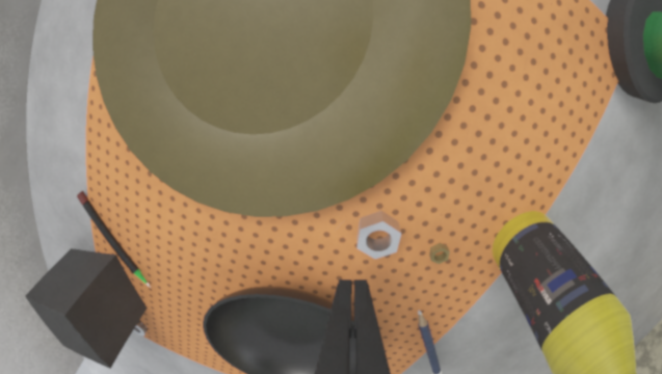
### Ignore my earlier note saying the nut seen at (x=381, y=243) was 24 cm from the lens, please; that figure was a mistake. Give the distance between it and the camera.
roughly 19.1 cm

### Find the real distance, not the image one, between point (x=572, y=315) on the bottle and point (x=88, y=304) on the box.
roughly 34.6 cm

